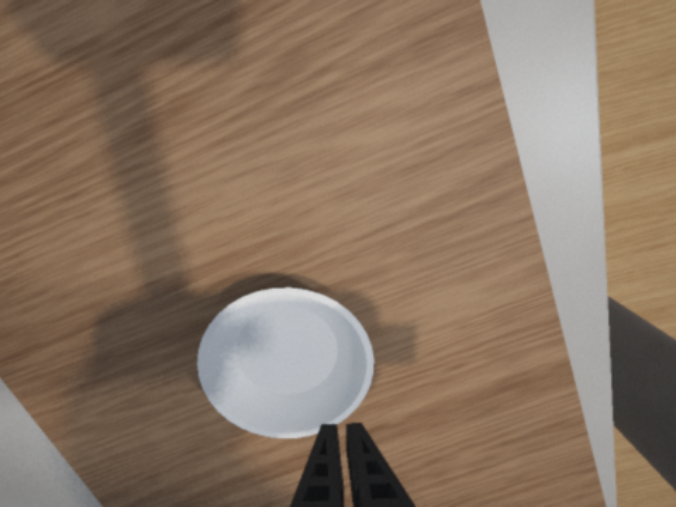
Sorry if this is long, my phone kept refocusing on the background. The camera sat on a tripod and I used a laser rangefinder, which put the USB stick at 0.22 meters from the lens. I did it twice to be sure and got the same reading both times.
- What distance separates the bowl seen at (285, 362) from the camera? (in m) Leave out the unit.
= 0.202
